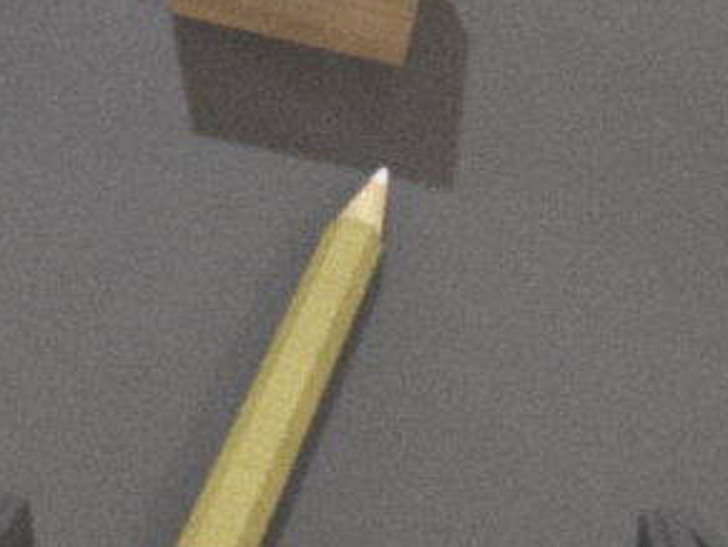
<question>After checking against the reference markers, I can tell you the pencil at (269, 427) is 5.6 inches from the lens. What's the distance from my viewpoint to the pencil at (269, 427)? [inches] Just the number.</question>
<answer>5.6</answer>
